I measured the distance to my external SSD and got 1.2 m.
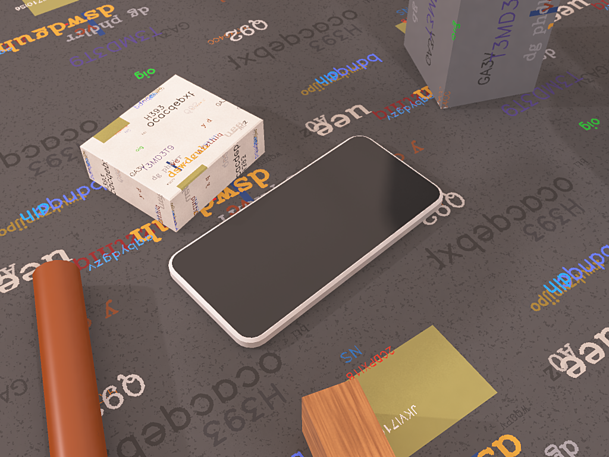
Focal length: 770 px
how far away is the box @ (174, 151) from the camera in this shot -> about 0.452 m
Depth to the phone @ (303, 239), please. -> about 0.436 m
